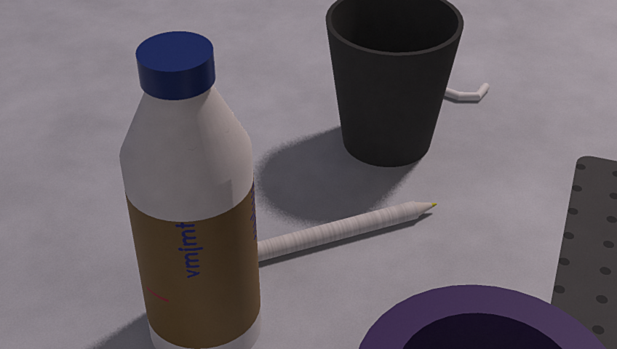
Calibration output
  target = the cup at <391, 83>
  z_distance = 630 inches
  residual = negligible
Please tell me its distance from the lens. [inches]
It looks closer to 19 inches, so I'd double-check that 630 inches.

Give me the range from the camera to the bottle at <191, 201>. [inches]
14 inches.

